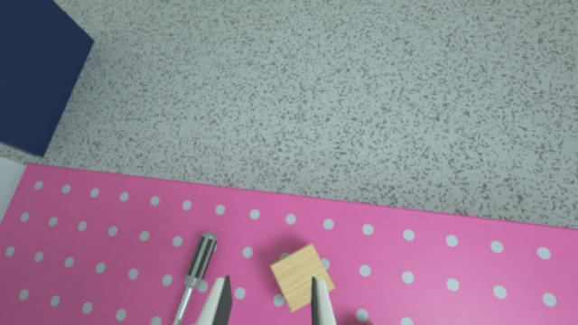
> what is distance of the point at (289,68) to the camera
1.126 m
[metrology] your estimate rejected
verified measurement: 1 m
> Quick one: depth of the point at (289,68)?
1 m
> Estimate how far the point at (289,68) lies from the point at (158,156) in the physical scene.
0.517 m
